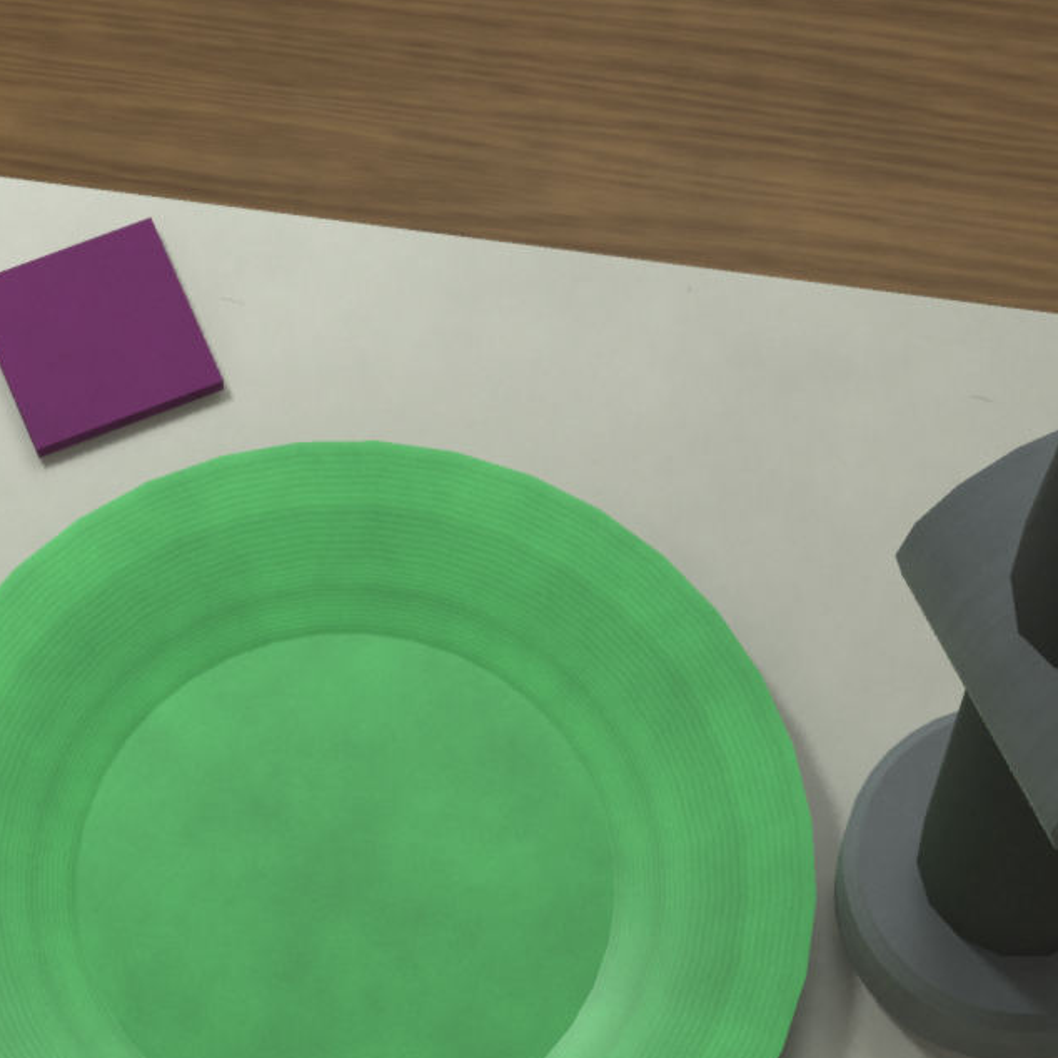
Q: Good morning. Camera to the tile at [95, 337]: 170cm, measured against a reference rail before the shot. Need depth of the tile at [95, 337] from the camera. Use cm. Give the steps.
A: Depth ≈ 170.0 cm (your figure)
No estimate is needed, so the answer is 170.0 cm.
